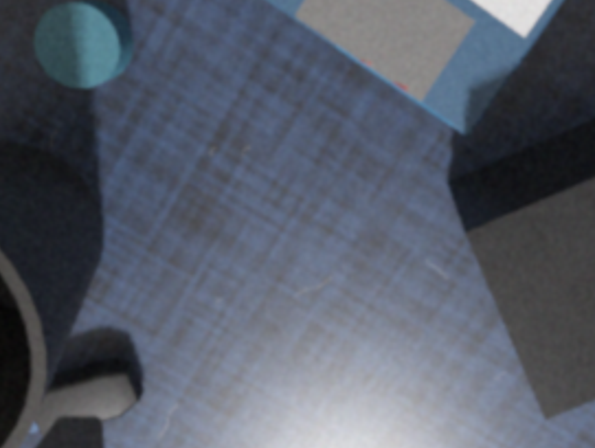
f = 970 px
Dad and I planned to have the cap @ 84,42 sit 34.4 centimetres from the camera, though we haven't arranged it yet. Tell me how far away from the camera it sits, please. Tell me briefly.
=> 26.9 centimetres.
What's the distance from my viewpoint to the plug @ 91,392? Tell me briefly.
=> Approximately 29.9 centimetres.
